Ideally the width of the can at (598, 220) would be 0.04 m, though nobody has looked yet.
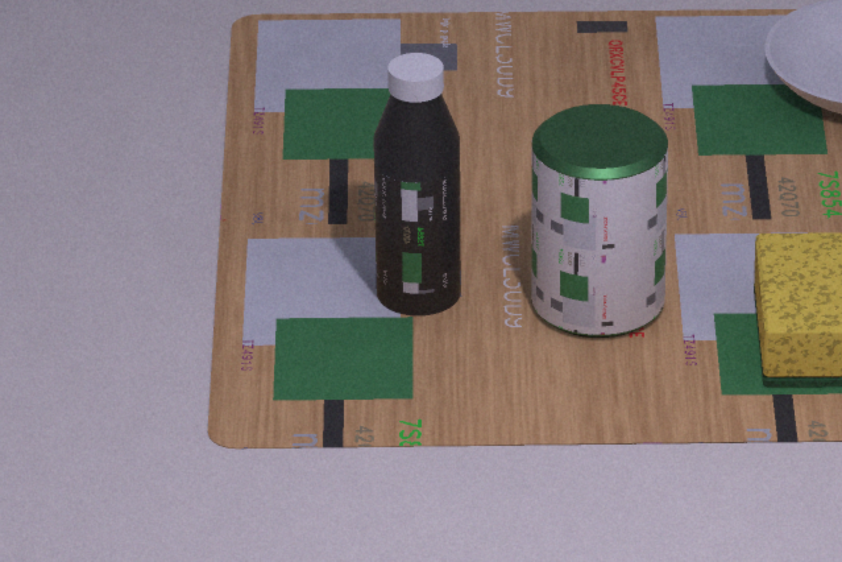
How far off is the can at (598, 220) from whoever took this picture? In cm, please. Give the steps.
Physical size ≈ 7.3 cm
Edges: (531, 220), (666, 220)
Apparent size = 666 − 531 = 135 px
Focal length ≈ 4730 px
Distance = focal length × physical size ÷ apparent size = 4730 × 7.3 ÷ 135 = 255.8 cm
